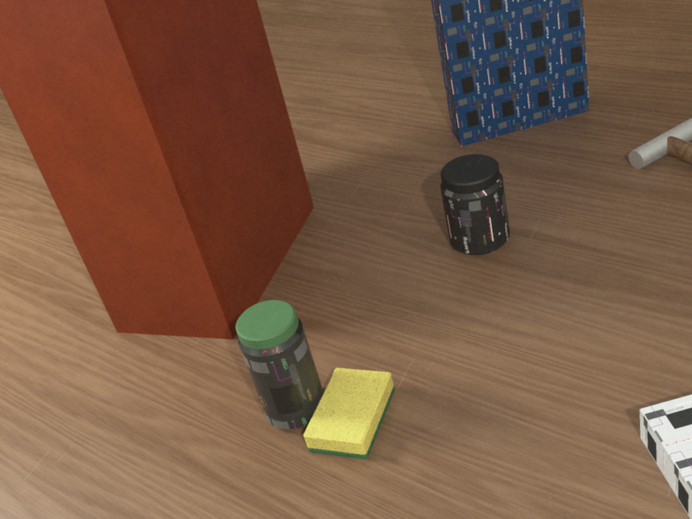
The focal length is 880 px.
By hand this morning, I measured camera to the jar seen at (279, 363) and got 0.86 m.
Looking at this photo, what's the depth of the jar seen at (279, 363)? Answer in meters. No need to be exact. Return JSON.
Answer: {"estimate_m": 0.86}
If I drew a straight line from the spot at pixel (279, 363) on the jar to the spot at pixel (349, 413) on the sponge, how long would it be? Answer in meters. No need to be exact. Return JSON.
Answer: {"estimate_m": 0.09}
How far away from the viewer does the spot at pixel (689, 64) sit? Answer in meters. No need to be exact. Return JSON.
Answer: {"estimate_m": 1.38}
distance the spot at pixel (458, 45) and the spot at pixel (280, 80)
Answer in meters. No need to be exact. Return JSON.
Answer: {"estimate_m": 0.52}
